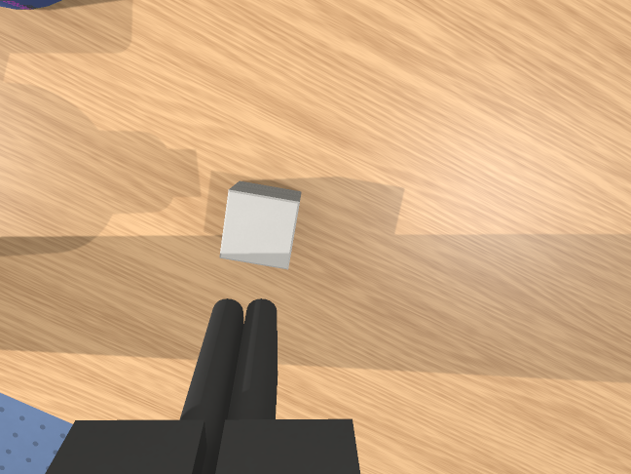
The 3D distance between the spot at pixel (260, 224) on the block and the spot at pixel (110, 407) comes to 5.6 inches.
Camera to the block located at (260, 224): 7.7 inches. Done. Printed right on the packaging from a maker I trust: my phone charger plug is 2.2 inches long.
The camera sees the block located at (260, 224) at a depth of 7.7 inches.
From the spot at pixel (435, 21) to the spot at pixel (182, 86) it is 4.6 inches.
